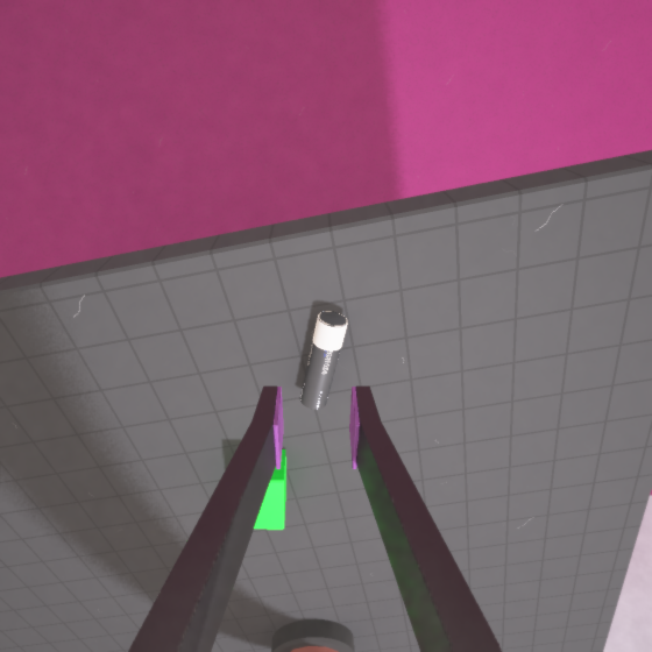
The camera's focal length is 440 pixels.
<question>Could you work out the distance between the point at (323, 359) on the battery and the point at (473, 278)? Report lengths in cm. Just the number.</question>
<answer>10.2</answer>
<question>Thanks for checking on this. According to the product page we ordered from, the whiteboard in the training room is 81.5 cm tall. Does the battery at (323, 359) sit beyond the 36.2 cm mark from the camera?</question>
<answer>No.</answer>
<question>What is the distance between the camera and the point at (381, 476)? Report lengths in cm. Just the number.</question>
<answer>12.5</answer>
